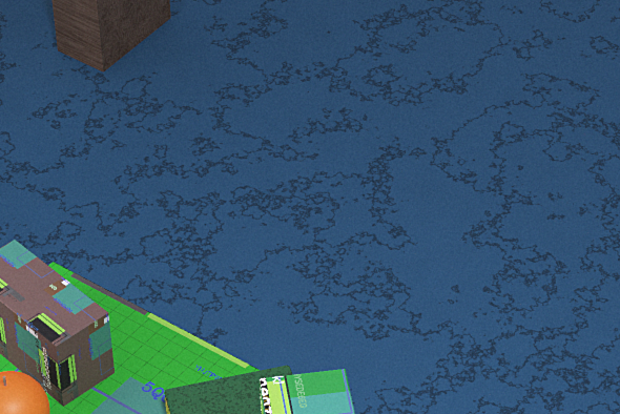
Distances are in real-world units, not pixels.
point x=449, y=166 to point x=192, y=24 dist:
0.51 m.
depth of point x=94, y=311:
2.03 m.
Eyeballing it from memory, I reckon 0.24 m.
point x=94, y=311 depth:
2.03 m.
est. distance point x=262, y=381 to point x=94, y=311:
0.28 m.
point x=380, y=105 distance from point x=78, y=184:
0.47 m.
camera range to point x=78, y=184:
3.38 m.
